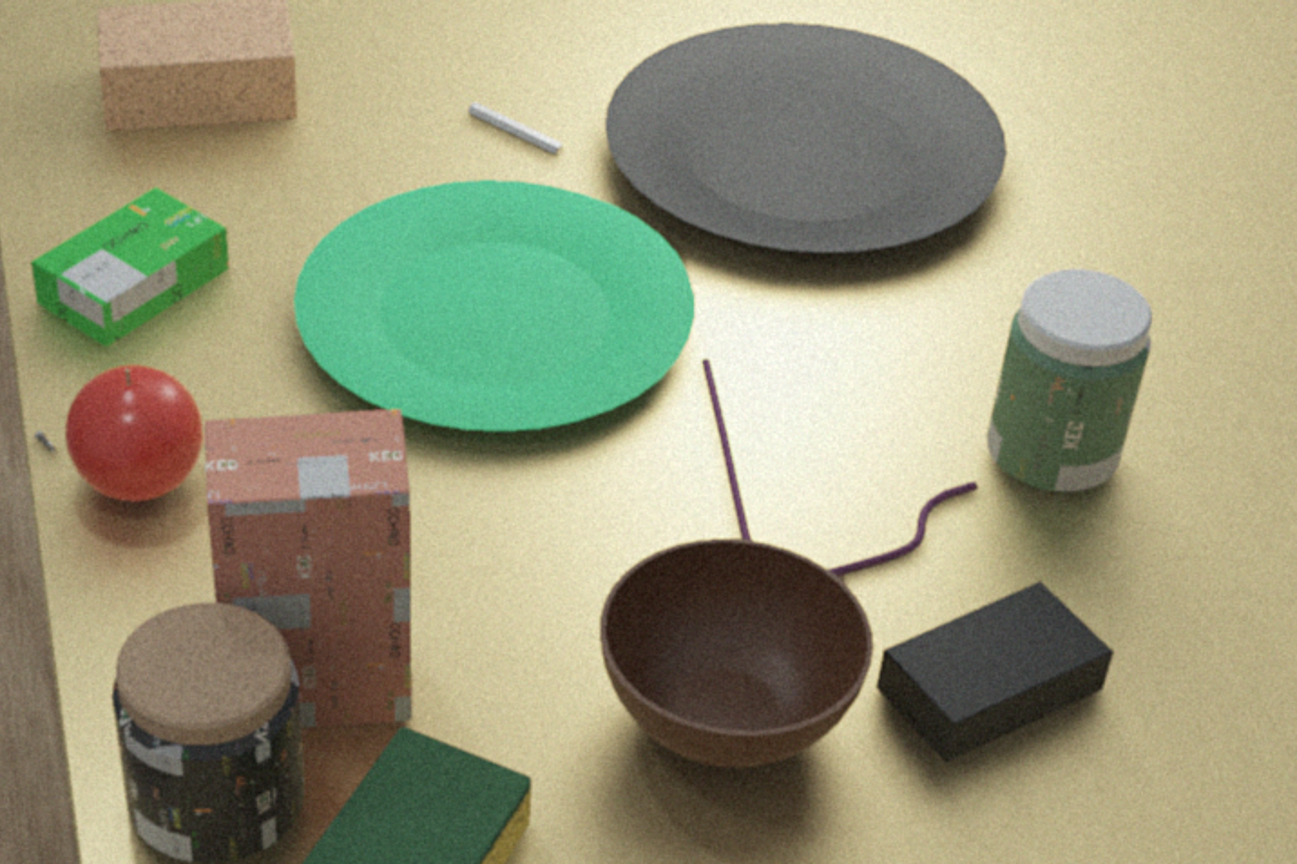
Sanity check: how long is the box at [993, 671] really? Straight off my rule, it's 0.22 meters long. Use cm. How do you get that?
Actual size = 22.0 cm (as stated)
Answer: 22.0 cm
